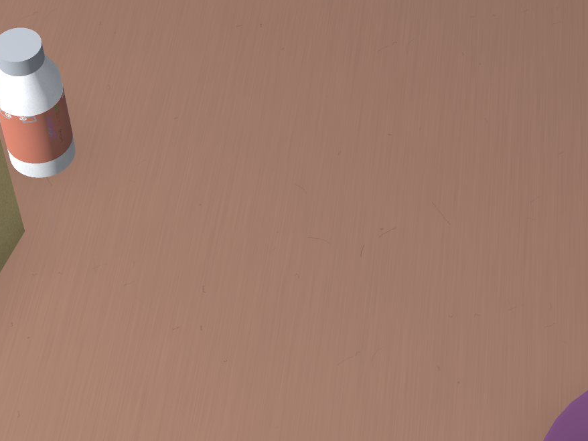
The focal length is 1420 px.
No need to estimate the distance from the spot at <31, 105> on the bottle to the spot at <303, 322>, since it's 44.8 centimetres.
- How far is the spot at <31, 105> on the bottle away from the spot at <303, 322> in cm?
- It comes to 44.8 centimetres.
